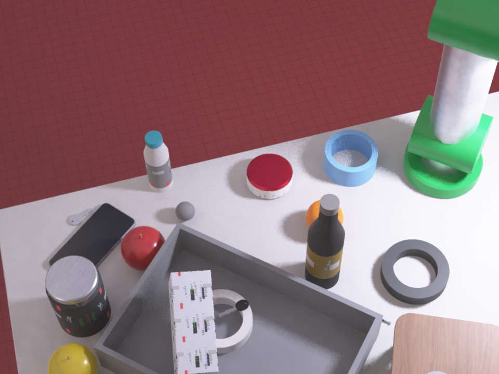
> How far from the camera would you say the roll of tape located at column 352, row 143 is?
1.68 m
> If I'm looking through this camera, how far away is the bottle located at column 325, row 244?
1.41 m
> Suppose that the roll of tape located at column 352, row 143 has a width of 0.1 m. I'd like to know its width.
0.1 m
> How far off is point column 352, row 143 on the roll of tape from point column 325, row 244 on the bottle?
0.34 m
